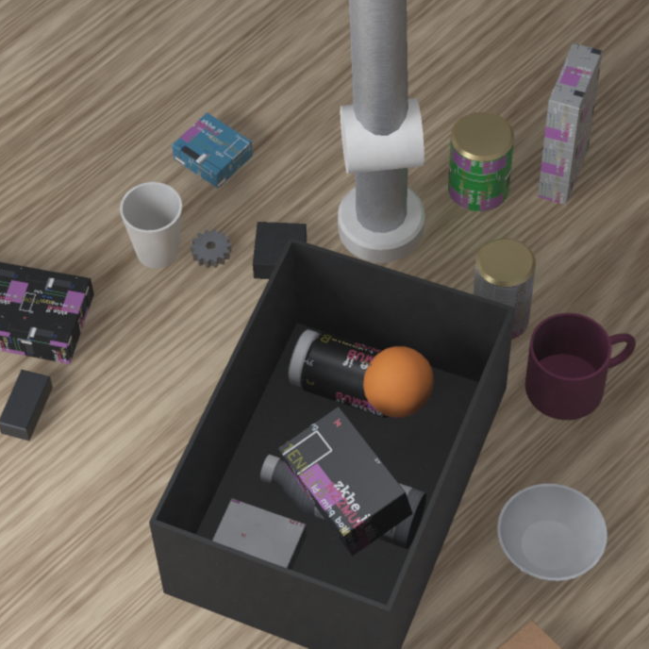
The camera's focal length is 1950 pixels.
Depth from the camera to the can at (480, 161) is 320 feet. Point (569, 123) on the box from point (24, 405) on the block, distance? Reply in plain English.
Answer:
Around 2.3 feet.
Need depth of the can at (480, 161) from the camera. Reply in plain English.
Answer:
It looks closer to 7.5 feet, so I'd double-check that 320 feet.
